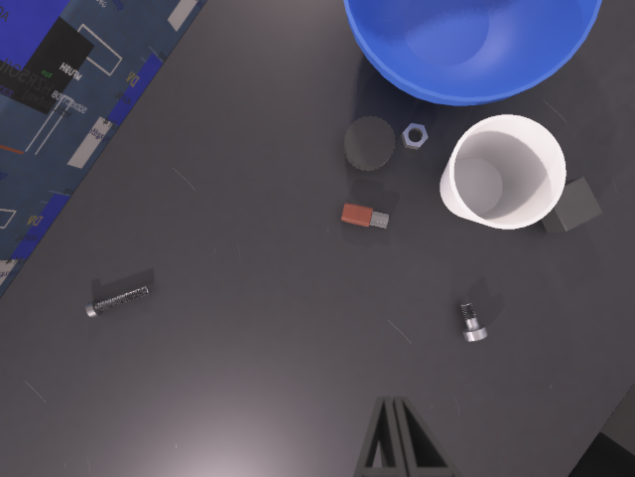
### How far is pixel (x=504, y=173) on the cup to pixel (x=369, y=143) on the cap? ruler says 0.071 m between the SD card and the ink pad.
Measured point to point, pixel (x=504, y=173) on the cup and pixel (x=369, y=143) on the cap are 0.118 m apart.

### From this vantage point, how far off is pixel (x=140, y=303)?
Measured from the camera, pixel (x=140, y=303) is 0.396 m away.

